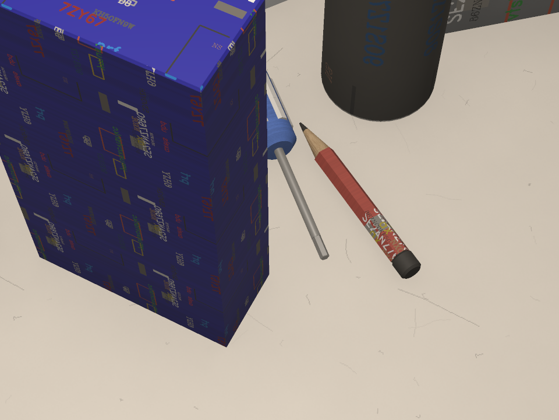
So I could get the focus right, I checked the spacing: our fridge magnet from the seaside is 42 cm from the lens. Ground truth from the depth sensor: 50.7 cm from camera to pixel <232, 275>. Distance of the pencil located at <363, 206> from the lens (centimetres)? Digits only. 58.4
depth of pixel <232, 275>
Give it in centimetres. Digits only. 50.7
